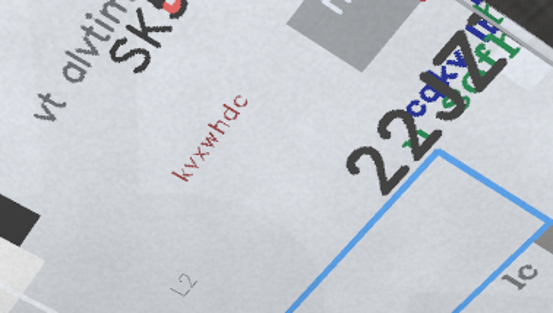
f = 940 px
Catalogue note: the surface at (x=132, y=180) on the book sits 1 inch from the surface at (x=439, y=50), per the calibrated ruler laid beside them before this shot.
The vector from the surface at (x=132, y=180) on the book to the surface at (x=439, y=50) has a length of 1 inch.
